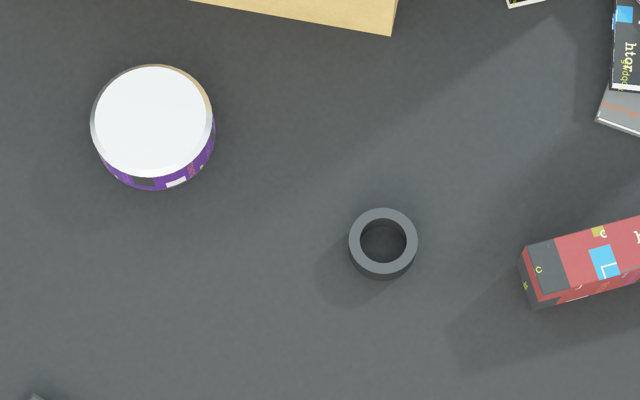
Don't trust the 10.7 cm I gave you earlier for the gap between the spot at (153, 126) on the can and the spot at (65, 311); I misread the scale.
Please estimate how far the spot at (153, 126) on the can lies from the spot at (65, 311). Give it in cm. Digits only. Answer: 14
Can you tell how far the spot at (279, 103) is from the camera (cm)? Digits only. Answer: 89.3
